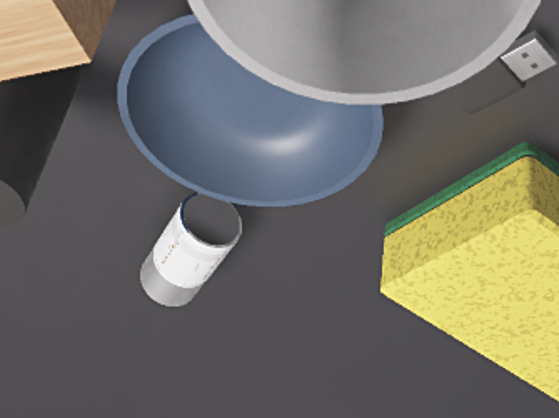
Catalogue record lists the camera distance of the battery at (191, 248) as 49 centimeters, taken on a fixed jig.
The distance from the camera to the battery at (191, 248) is 49 centimeters.
